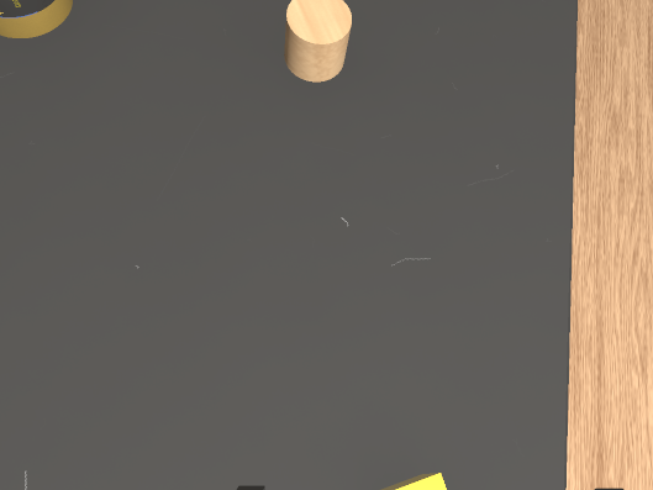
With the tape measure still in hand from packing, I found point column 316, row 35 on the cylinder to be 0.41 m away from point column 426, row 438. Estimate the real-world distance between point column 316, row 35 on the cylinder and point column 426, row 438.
0.41 m
